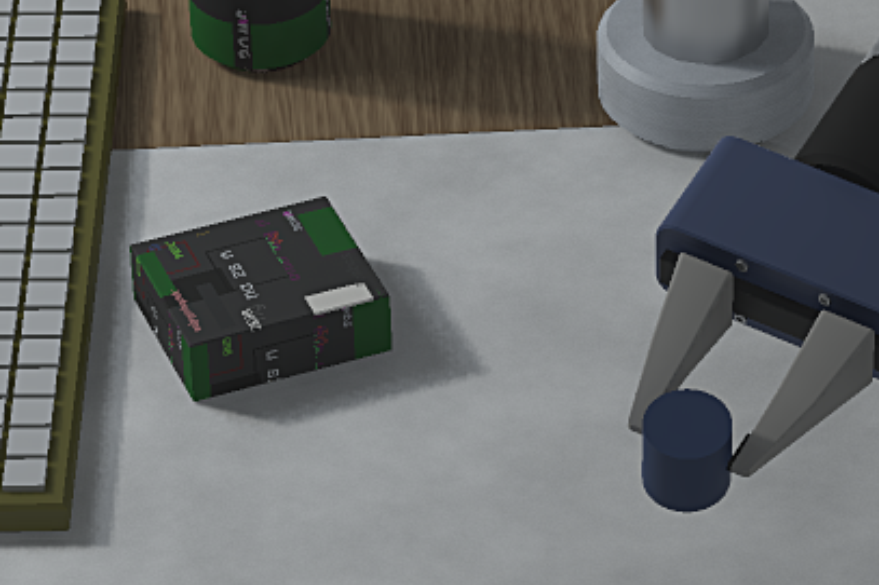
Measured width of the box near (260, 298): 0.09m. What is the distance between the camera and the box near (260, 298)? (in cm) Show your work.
Physical size ~ 9.0 cm (given)
Endpoints: (153, 325), (370, 269)
Size in pixels = sqrt((370 - 153)**2 + (325 - 269)**2) = 224 px
Focal length ~ 5560 px
Distance from the camera = focal length * physical size / size in pixels = 5560 * 9.0 / 224 = 223.4 cm
